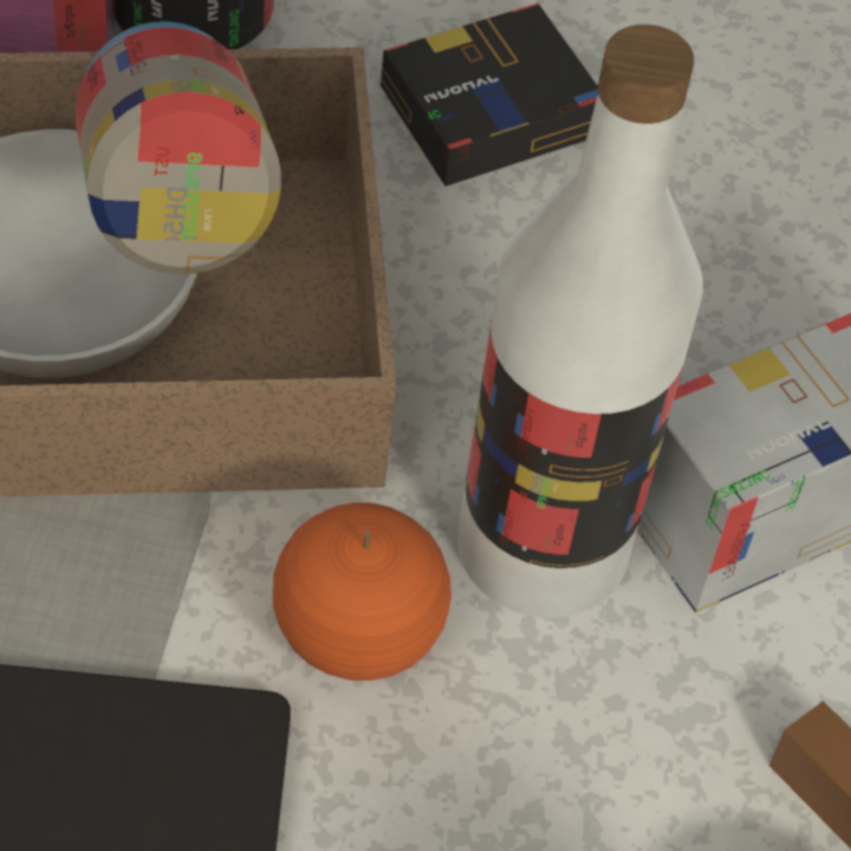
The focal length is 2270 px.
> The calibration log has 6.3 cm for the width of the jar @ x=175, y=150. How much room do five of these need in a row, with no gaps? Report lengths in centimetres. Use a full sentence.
That comes to 31.5 cm.
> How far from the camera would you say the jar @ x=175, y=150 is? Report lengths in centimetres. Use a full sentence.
The distance from the camera to the jar @ x=175, y=150 is 75.8 cm.
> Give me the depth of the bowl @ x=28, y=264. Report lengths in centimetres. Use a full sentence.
The depth of the bowl @ x=28, y=264 is 87.9 cm.
